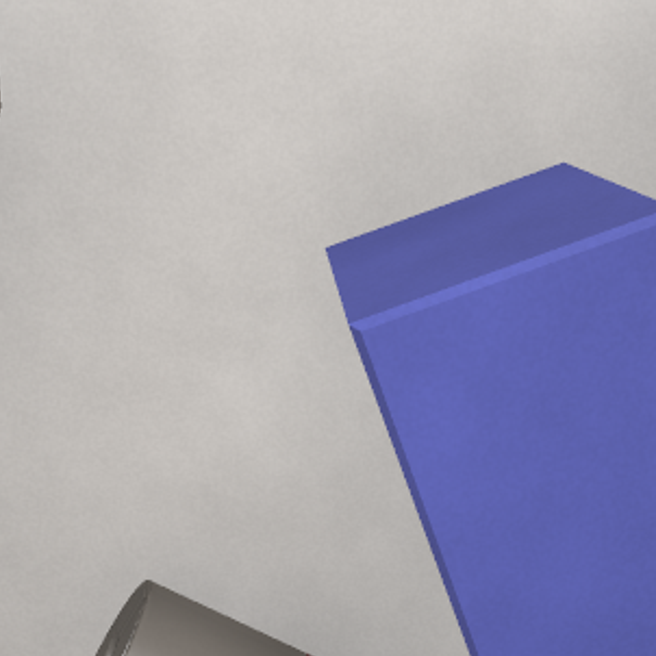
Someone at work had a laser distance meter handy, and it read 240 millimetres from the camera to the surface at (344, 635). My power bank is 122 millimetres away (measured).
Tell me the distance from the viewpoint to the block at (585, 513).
166 millimetres
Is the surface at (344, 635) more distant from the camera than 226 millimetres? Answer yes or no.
yes
